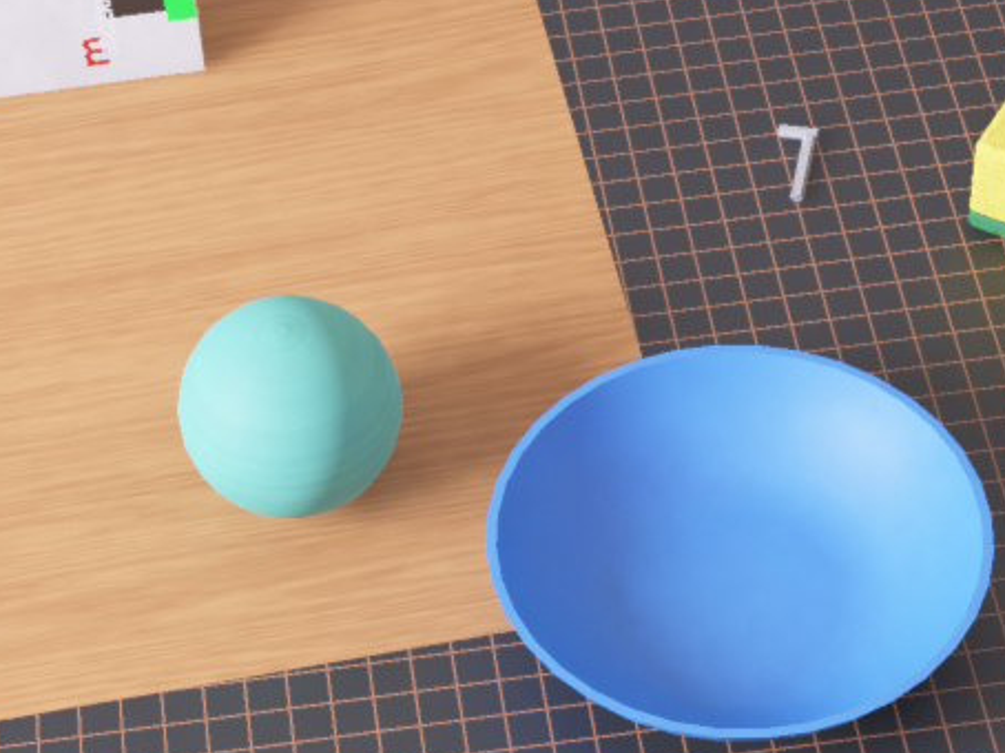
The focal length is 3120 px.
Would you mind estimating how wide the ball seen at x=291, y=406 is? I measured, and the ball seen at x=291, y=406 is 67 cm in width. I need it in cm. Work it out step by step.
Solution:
67 cm can't be right, so I'll go by the picture.
Depth ≈ 94.3 cm
Endpoints: (211, 328), (368, 484)
Span in the image = √((368 - 211)² + (484 - 328)²) = 221 px
True span = depth × span in the image / focal length = 94.3 × 221 / 3120 = 6.7 cm
